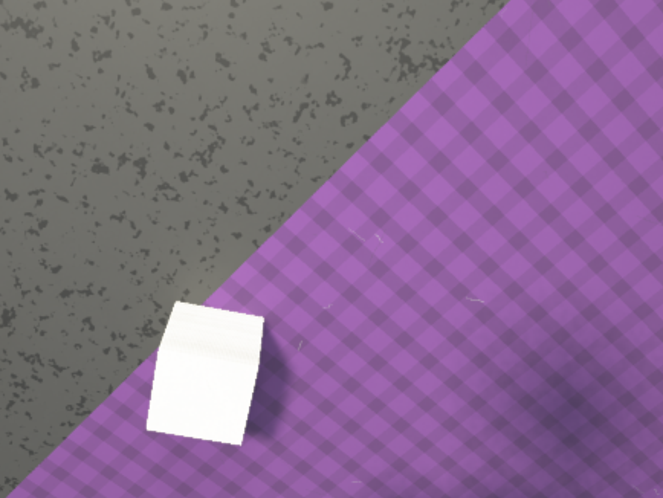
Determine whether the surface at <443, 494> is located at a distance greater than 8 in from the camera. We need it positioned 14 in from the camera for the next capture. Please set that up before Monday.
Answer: Yes.
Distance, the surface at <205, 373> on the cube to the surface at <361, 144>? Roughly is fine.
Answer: 3 in.
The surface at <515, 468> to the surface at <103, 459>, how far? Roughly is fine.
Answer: 6 in.
